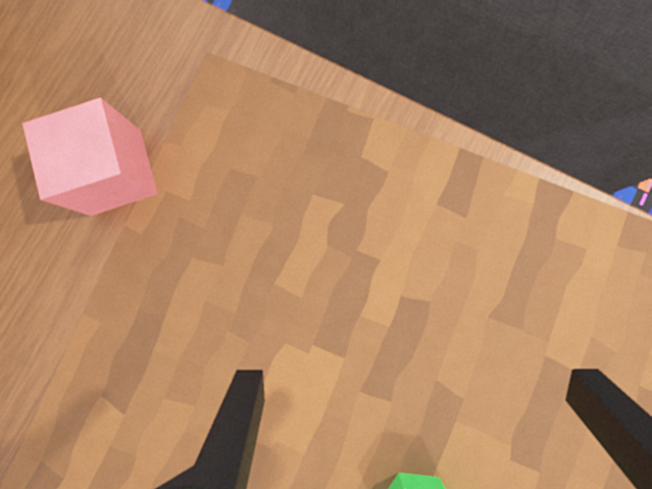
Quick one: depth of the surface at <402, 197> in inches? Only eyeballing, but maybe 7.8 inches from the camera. 9.8
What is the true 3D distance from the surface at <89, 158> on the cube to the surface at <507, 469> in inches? 10.9
